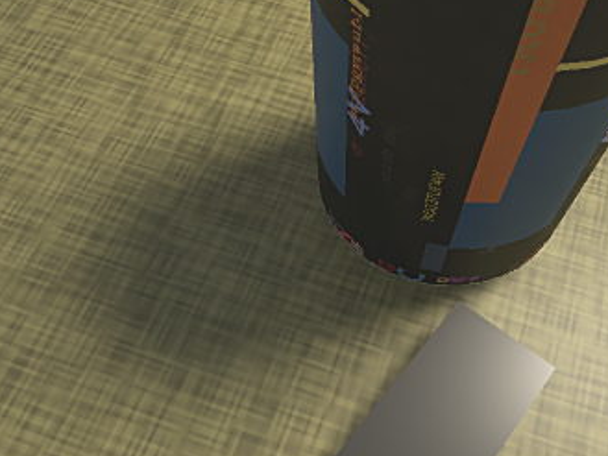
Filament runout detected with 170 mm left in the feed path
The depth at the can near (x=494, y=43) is 93 mm.
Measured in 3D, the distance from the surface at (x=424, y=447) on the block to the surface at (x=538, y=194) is 62 mm.
